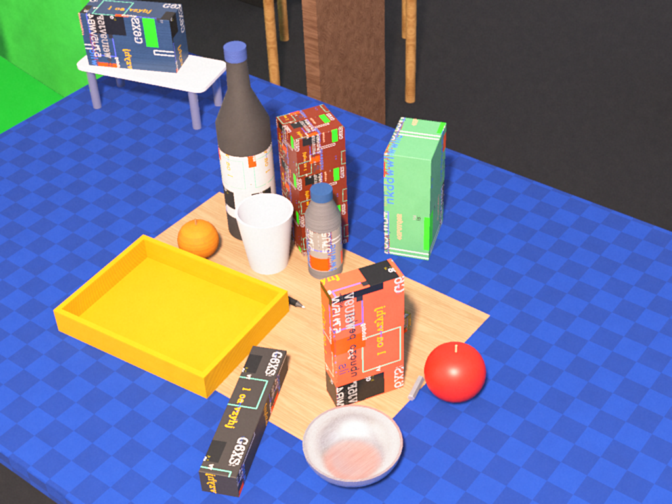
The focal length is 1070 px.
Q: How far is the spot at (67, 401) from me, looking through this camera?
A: around 1.3 m
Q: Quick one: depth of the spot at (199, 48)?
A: around 3.3 m
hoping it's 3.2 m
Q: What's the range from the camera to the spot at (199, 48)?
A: around 3.3 m
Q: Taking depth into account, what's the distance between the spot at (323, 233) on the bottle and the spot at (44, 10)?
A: around 1.6 m
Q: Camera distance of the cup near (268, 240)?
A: around 1.5 m
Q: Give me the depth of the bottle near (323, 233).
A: around 1.4 m
